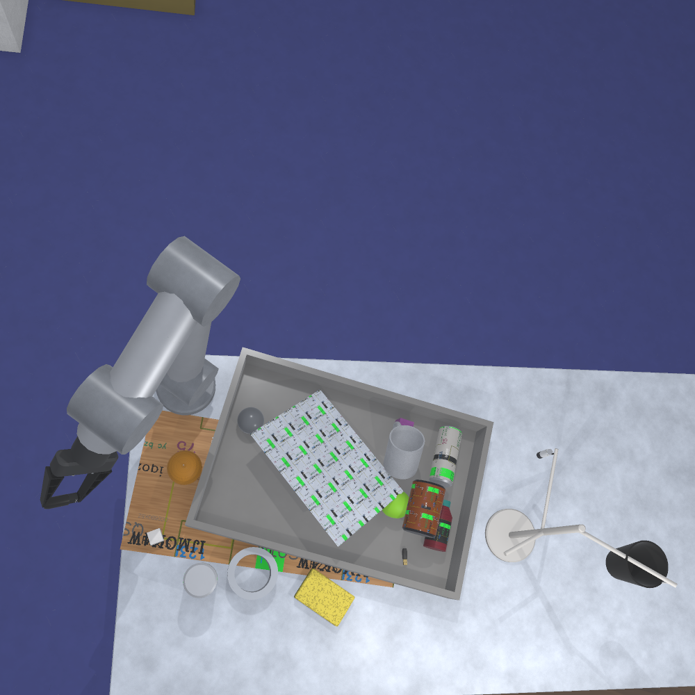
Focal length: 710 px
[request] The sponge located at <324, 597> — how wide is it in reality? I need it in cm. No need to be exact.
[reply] 7 cm
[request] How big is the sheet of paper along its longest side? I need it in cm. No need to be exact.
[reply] 30 cm
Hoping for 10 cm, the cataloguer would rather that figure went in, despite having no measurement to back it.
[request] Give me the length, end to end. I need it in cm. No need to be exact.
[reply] 30 cm
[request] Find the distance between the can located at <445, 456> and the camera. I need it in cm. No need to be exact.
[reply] 159 cm
